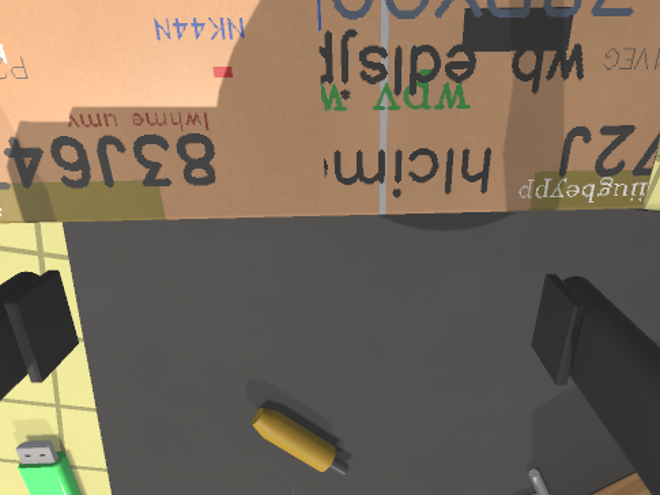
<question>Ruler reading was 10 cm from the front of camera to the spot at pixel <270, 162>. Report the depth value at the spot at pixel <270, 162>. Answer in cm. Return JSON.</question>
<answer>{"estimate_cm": 10}</answer>
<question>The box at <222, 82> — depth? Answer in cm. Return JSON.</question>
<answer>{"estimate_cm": 9.4}</answer>
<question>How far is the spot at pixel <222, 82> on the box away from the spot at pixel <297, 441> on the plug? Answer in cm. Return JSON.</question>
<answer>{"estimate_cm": 14.8}</answer>
